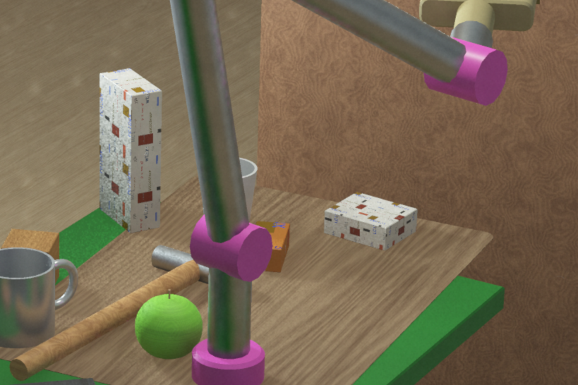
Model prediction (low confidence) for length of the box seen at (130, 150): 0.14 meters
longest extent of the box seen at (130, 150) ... 0.19 meters
